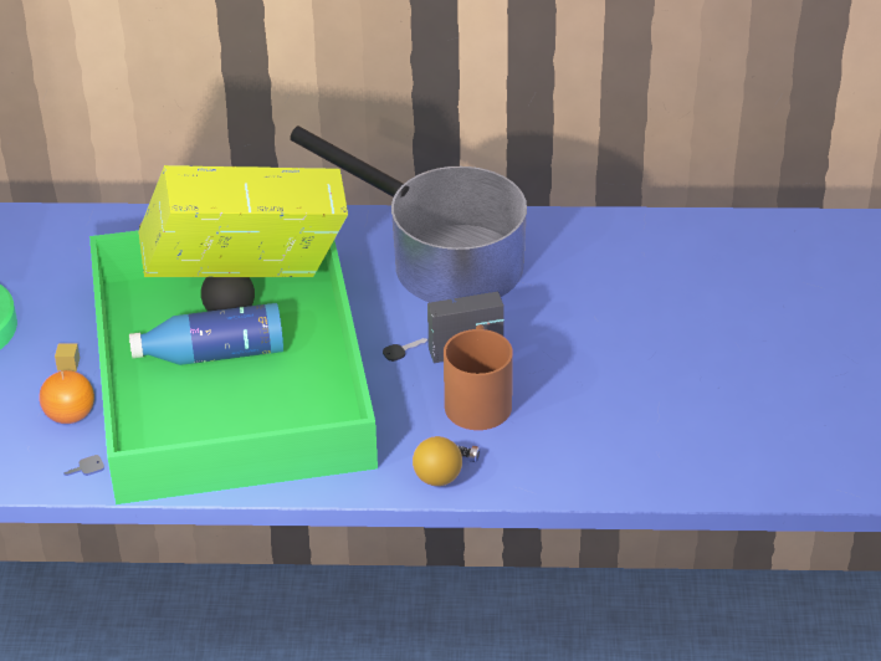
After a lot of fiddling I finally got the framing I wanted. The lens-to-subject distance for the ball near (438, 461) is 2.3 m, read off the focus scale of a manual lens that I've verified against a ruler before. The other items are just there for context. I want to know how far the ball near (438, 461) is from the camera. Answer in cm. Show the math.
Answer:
Distance: about 230.0 cm (given)
No estimate is needed, so the answer is 230.0 cm.
